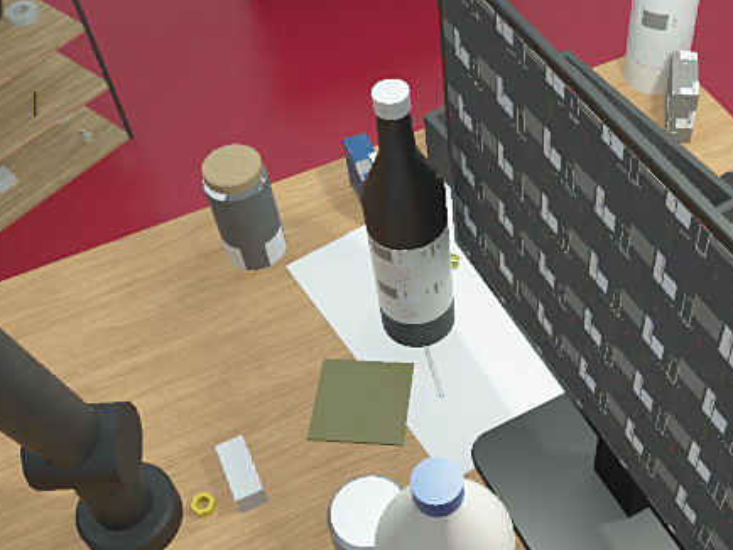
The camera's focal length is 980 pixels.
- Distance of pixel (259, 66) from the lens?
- 2436 mm.
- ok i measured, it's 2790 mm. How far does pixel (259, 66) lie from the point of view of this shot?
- 2790 mm.
